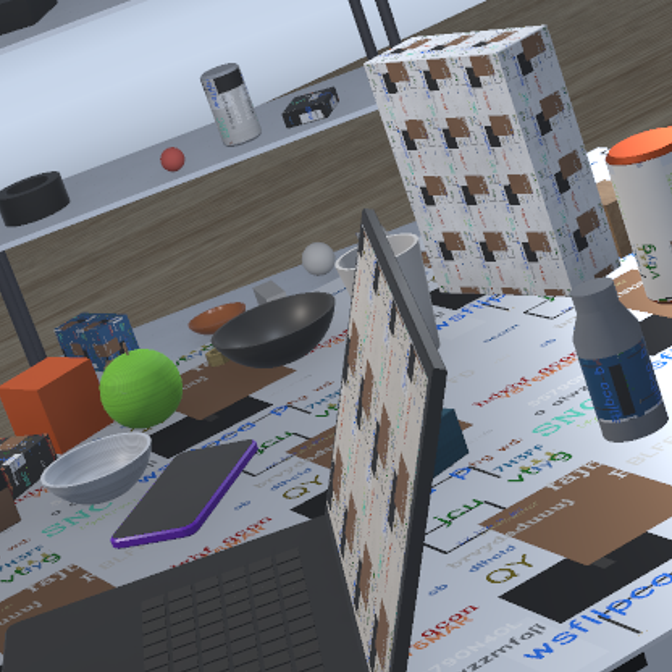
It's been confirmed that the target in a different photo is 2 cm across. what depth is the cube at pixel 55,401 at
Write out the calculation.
True size ≈ 8.0 cm
Opposite edges: (13, 426), (98, 383)
Apparent size = √((98 - 13)² + (426 - 383)²) = 95 px
Focal length ≈ 2450 px
Distance = focal length × true size / apparent size = 2450 × 8.0 / 95 = 206.3 cm
